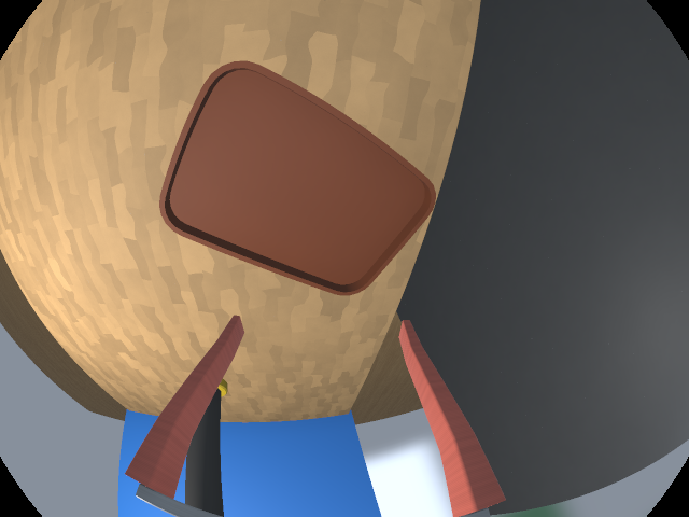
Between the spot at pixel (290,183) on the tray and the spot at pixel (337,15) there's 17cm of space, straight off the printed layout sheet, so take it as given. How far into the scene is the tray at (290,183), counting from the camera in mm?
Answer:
228
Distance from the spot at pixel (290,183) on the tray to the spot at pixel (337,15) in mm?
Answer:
170
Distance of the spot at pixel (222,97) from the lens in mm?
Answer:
163
